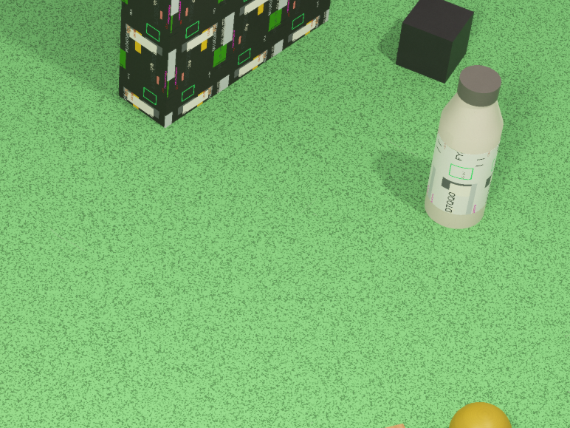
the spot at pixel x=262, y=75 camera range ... 1.59 m
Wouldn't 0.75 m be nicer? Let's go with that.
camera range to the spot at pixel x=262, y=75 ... 1.59 m
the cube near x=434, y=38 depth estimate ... 1.57 m
